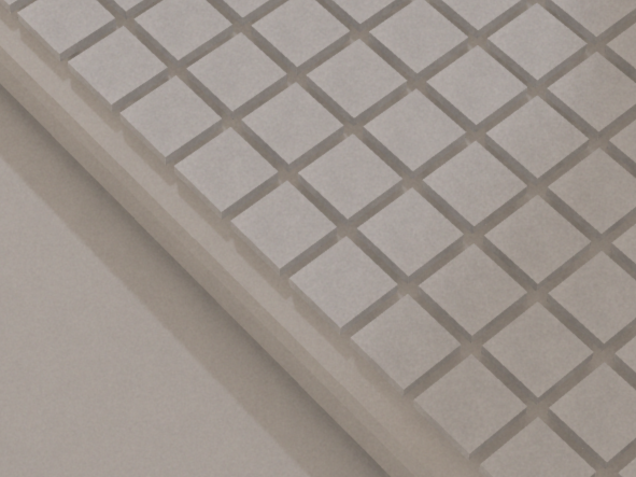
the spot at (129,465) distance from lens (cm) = 39.7
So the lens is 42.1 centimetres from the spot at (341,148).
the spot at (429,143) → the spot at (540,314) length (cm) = 4.8
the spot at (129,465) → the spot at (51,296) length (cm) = 4.5
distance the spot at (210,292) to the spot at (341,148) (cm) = 4.2
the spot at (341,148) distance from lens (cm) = 42.1
